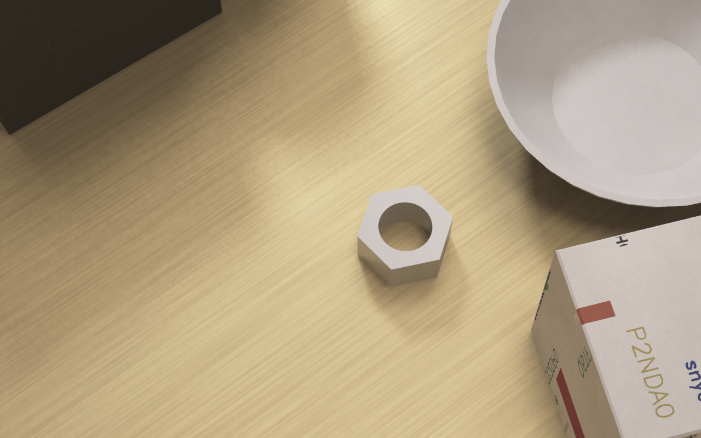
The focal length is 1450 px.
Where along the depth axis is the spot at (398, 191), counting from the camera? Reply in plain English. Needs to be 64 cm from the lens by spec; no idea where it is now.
Roughly 55.2 cm.
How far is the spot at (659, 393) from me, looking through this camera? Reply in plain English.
It's about 45.8 cm away.
